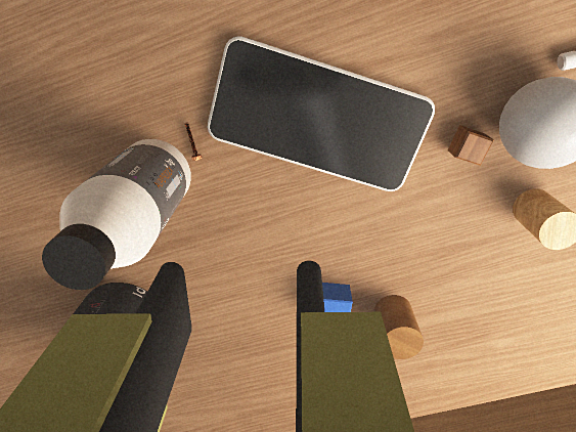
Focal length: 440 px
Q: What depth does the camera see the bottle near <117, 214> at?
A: 9 inches
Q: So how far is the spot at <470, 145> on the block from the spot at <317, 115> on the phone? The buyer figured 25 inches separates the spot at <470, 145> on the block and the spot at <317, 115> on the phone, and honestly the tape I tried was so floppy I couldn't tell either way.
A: 4.1 inches
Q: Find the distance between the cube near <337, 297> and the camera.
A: 13.6 inches
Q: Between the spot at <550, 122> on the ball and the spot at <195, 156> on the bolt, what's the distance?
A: 9 inches
